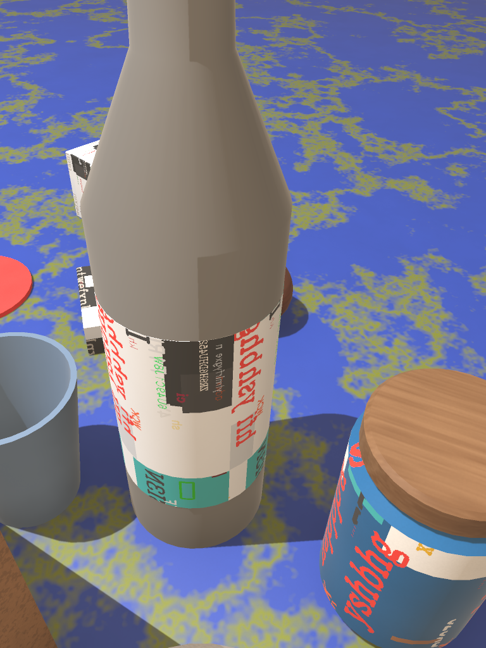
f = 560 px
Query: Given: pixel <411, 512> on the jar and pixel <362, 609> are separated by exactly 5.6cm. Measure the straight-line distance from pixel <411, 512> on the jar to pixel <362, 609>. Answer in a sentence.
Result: Taking depth into account, pixel <411, 512> on the jar and pixel <362, 609> are 5.6cm apart.
